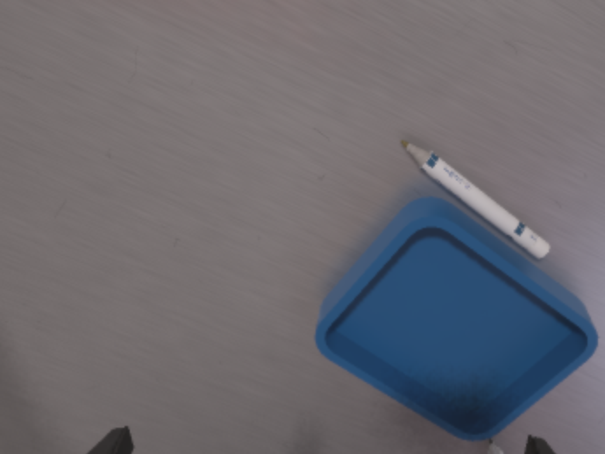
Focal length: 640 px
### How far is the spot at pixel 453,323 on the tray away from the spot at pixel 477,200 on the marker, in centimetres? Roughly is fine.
10

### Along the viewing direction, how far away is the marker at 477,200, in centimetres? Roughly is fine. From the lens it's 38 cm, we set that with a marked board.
38

